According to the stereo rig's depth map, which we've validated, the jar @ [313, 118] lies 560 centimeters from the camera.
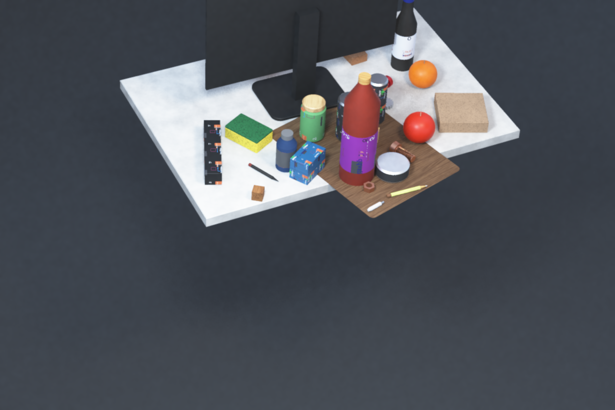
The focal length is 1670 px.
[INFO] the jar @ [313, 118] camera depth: 560 centimeters.
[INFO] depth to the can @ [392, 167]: 553 centimeters.
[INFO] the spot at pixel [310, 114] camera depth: 559 centimeters.
